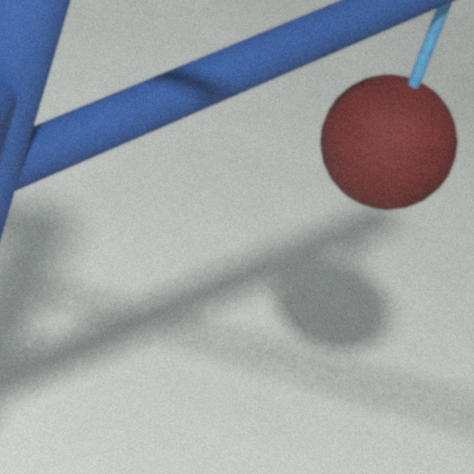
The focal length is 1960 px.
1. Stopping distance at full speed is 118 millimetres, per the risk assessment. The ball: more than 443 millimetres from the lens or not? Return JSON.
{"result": true}
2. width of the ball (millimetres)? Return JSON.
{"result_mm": 39}
